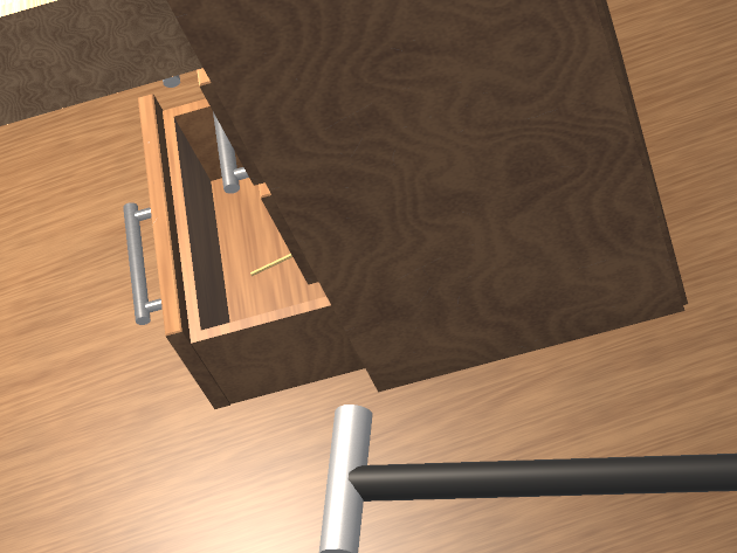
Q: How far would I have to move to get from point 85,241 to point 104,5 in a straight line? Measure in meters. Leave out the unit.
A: 0.52
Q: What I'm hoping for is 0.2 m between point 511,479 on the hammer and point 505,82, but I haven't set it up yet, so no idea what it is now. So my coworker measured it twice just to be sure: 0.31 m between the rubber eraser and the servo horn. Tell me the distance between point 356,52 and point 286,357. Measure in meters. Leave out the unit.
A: 0.35
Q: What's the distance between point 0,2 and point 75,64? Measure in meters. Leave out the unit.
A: 0.11
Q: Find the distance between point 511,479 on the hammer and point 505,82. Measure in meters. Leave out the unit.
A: 0.31
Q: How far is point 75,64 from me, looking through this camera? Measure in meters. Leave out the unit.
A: 1.34
